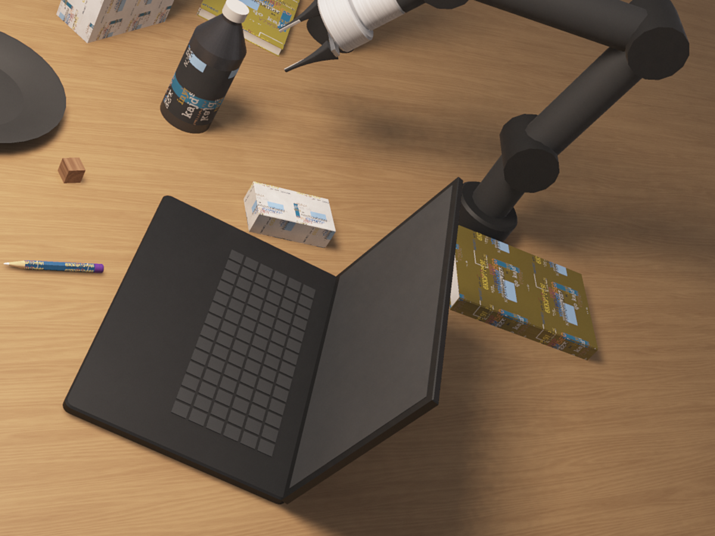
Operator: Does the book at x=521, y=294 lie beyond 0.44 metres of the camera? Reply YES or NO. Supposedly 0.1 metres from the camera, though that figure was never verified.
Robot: YES.
